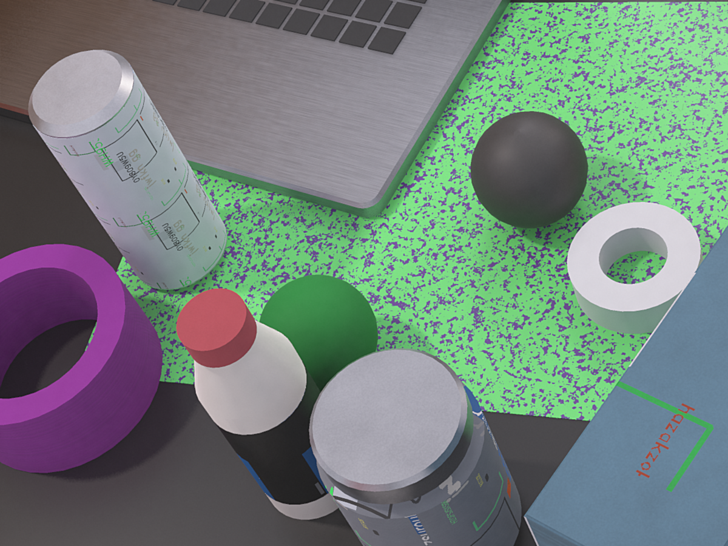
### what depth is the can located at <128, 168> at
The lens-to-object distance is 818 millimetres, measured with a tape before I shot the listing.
818 millimetres

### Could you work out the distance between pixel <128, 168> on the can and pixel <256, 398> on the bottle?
165 millimetres

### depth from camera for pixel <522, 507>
766 millimetres

